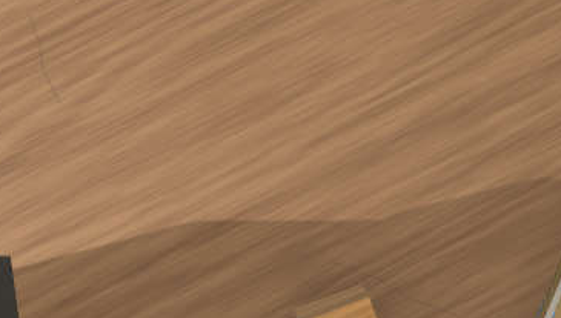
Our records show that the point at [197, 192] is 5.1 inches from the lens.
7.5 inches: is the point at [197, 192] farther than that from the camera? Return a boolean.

false

